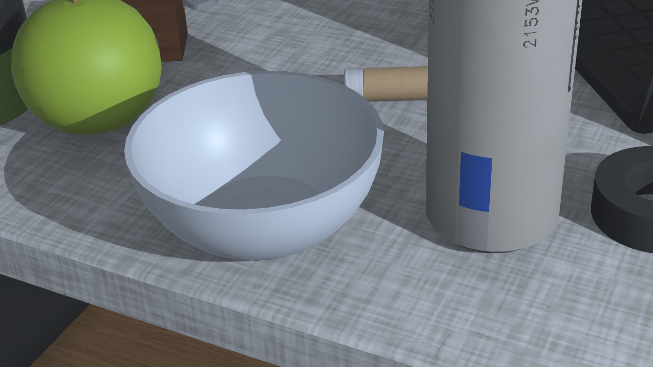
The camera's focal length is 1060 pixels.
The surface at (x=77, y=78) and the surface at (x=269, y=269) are 0.144 m apart.
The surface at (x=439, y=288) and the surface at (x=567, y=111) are 0.094 m apart.
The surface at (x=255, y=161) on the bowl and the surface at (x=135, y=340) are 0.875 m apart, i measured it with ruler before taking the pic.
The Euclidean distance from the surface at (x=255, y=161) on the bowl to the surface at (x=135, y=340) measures 0.875 m.
